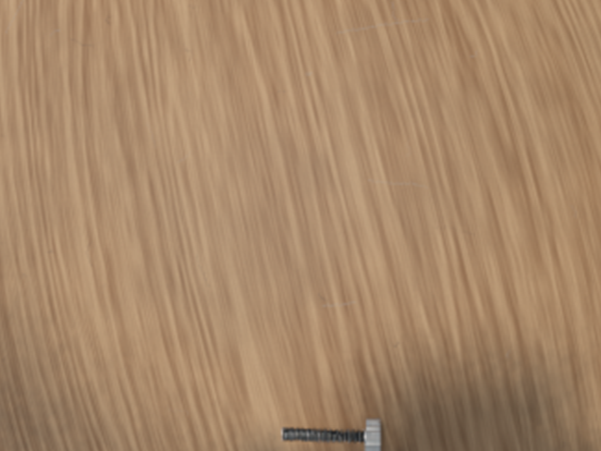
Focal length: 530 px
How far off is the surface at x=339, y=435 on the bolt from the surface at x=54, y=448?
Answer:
roughly 13.5 centimetres
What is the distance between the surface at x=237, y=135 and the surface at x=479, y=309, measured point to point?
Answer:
roughly 12.1 centimetres
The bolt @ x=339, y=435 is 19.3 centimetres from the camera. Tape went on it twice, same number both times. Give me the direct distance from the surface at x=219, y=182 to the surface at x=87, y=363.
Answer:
roughly 9.8 centimetres
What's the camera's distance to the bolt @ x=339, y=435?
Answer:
19.3 centimetres
